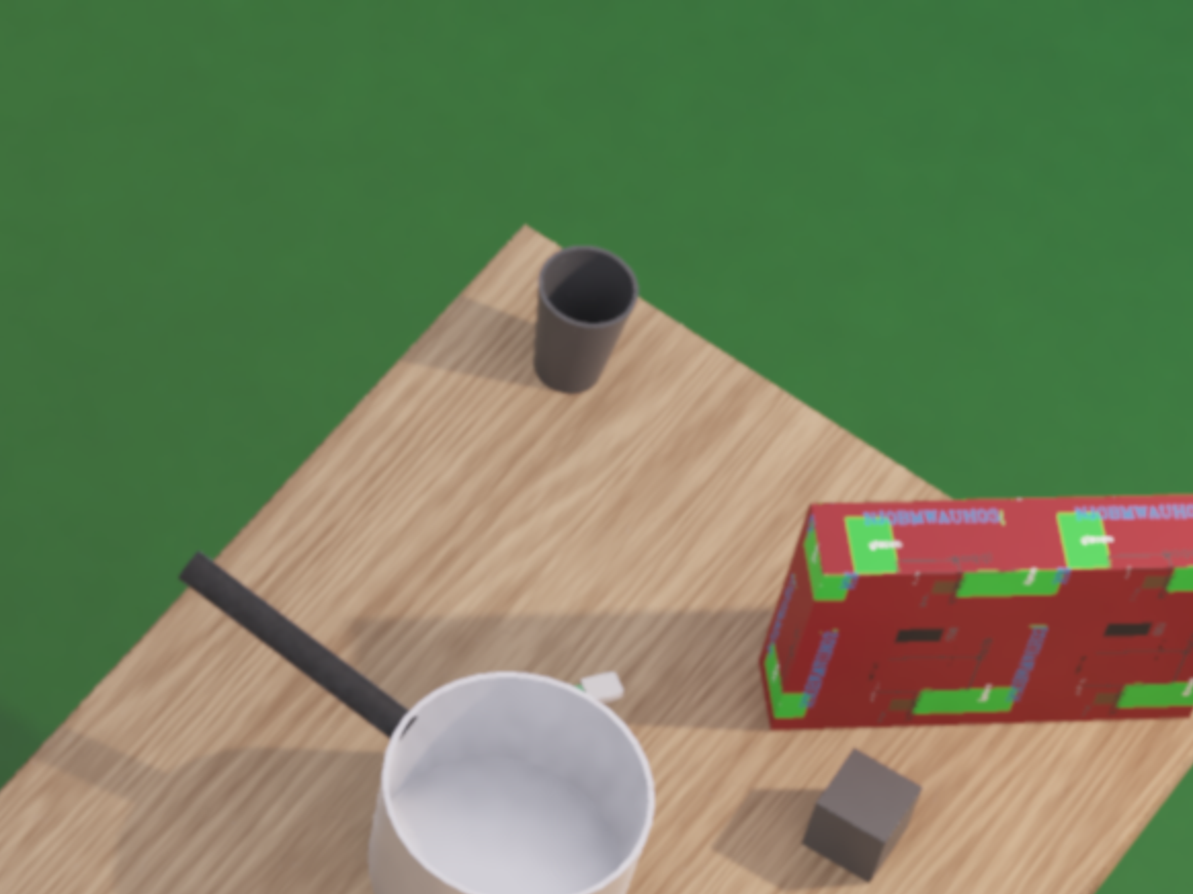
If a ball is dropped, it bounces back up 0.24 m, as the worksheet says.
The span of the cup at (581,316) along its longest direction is 0.1 m.
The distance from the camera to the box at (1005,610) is 3.74 m.
